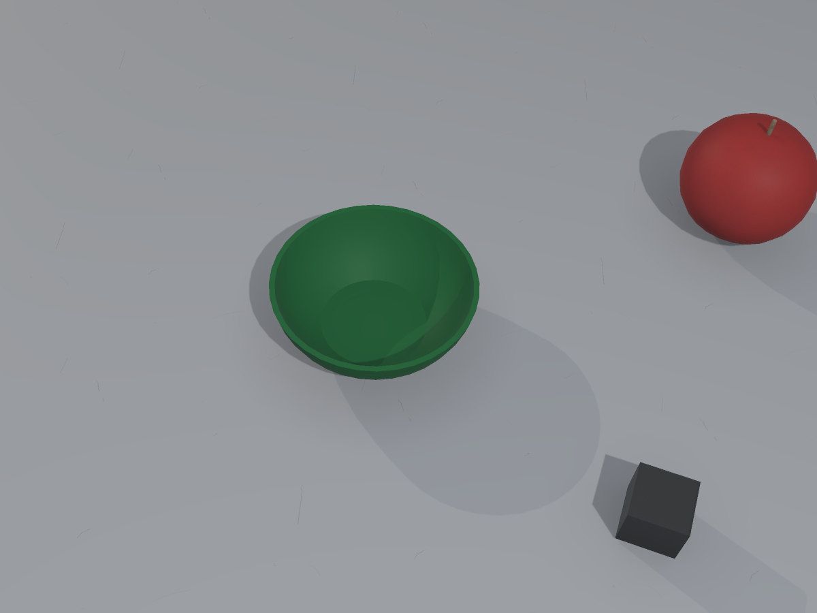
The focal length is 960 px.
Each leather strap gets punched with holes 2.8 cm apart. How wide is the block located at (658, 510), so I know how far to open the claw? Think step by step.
Depth ≈ 45.2 cm
Edges: (624, 499), (693, 522)
Size in pixels = √((693 - 624)² + (522 - 499)²) = 73 px
Physical size = depth × size in pixels / focal length = 45.2 × 73 / 960 = 3.4 cm
